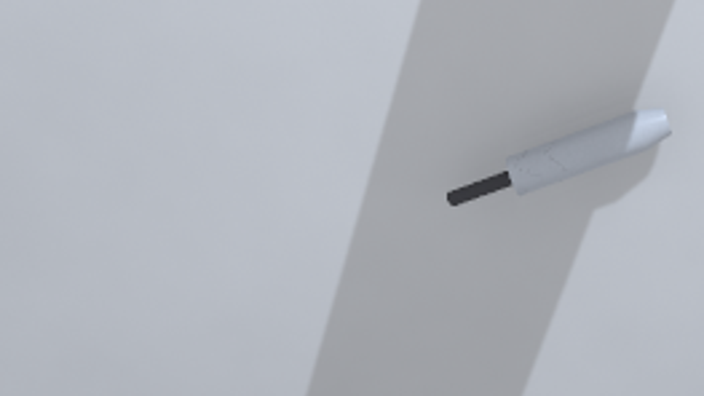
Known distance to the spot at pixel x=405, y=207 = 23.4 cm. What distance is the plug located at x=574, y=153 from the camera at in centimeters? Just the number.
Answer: 20.8
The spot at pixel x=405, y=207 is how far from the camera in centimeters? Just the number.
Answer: 23.4
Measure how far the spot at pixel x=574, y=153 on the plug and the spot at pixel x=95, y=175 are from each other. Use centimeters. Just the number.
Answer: 12.4
